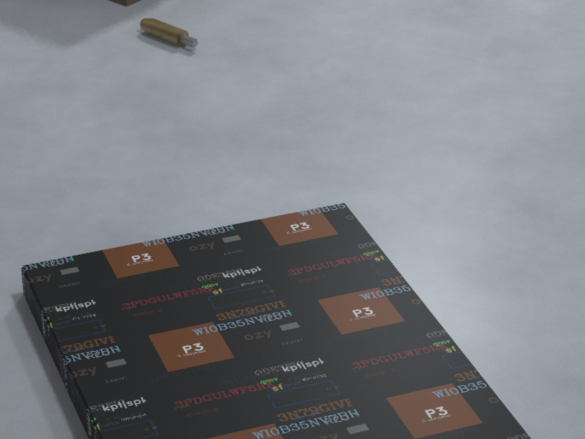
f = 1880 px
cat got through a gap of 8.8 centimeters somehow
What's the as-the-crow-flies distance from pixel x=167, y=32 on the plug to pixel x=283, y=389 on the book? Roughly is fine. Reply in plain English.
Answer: approx 39 centimeters
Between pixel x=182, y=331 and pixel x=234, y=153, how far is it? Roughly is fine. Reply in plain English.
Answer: The distance is about 20 centimeters.
